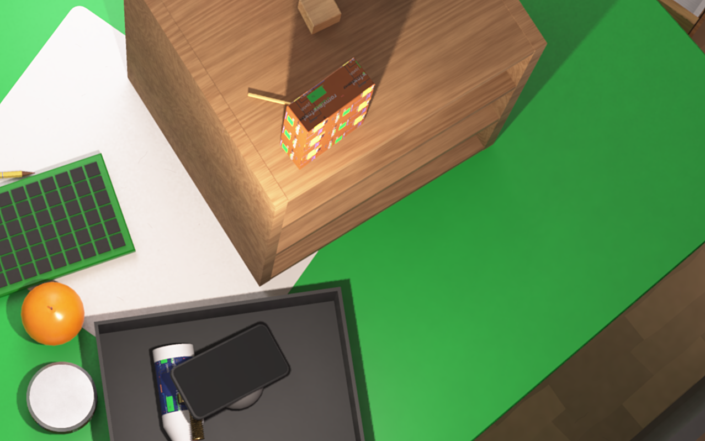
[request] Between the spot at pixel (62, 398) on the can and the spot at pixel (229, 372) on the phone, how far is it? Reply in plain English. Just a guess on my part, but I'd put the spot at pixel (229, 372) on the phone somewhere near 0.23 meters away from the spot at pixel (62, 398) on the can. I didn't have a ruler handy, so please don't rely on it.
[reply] Estimated: 0.21 meters.
